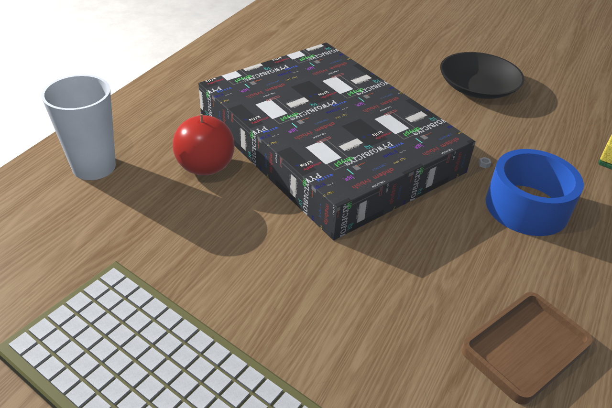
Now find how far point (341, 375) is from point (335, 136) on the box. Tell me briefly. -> About 286 mm.
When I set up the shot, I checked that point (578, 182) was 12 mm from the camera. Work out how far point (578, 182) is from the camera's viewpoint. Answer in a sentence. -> About 660 mm, going by the photo. Is 12 mm a typo?
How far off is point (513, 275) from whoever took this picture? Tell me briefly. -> Close to 620 mm.
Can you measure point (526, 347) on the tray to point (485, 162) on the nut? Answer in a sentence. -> That's roughly 265 mm.
